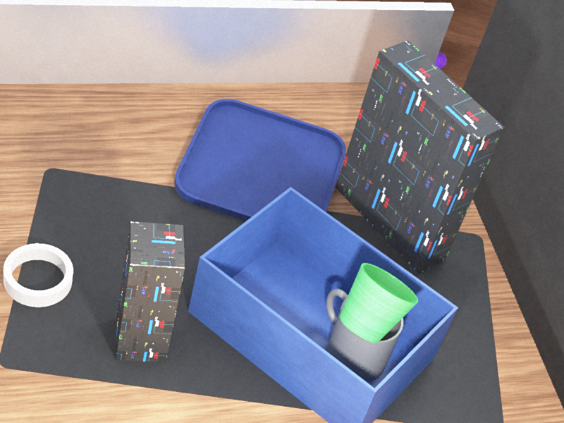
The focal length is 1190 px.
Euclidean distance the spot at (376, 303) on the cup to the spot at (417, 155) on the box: 0.28 metres
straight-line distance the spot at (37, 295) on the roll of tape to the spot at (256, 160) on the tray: 0.46 metres
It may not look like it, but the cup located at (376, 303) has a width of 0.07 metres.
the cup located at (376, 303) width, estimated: 0.07 metres
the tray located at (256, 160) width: 0.23 metres
